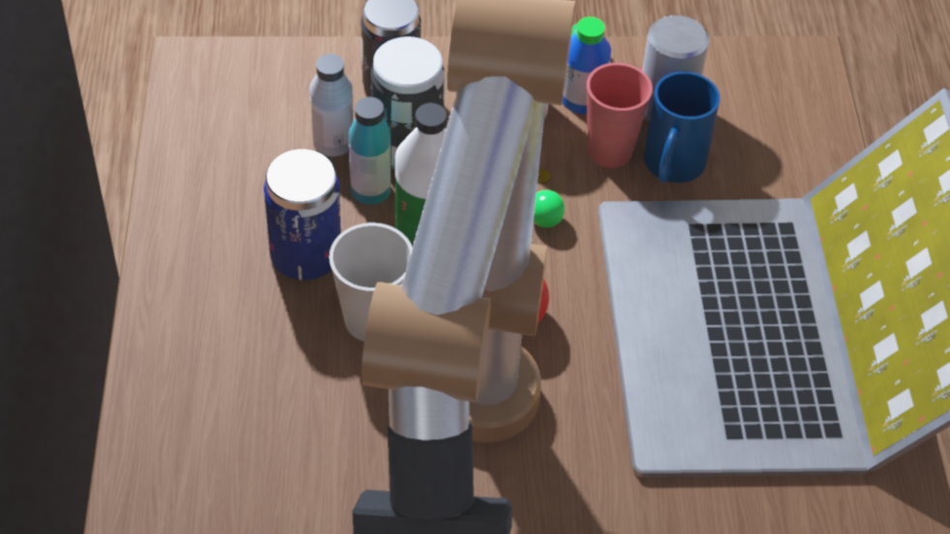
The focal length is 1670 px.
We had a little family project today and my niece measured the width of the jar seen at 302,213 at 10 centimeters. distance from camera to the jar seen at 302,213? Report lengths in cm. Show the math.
Real span = 10.0 cm, as given
Endpoints: (266, 216), (340, 213)
Span in the image = √((340 − 266)² + (216 − 213)²) = 74 px
Depth = focal length × real span ÷ span in the image = 1670 × 10.0 ÷ 74 = 225.7 cm
